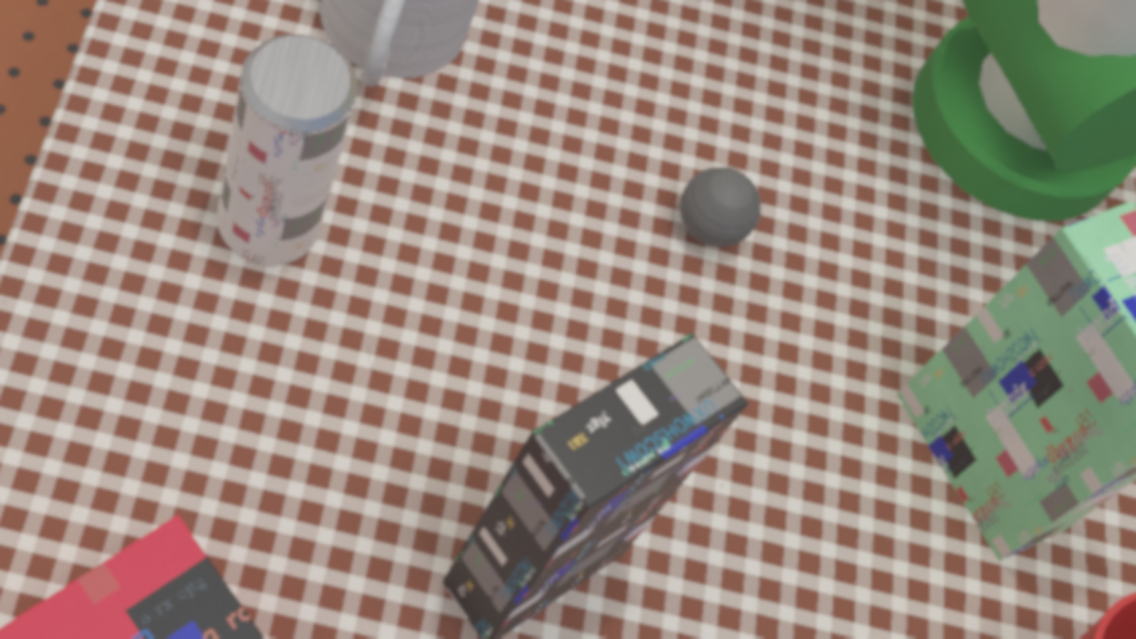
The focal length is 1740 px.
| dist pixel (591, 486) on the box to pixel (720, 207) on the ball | 28.4cm |
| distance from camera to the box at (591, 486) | 65.5cm |
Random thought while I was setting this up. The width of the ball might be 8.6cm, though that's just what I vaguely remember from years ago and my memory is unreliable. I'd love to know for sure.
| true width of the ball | 4.2cm |
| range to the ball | 90.6cm |
